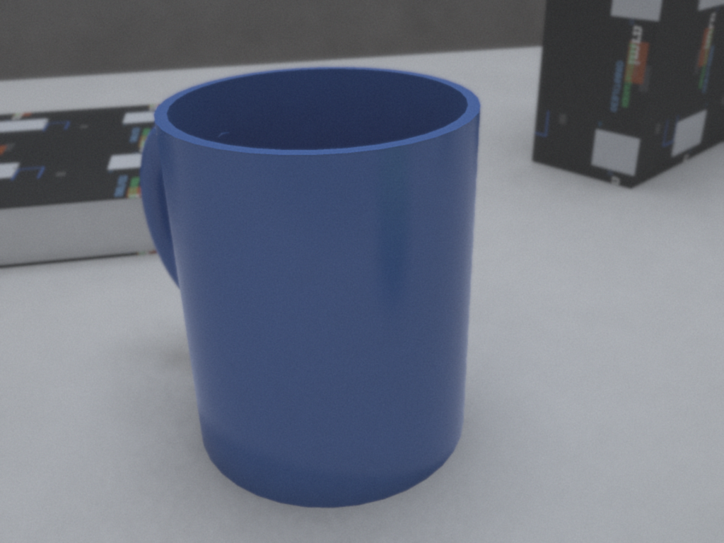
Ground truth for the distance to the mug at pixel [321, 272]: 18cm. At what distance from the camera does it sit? 18cm.
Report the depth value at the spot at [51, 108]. About 60.5cm.
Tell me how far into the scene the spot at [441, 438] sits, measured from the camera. About 22.4cm.
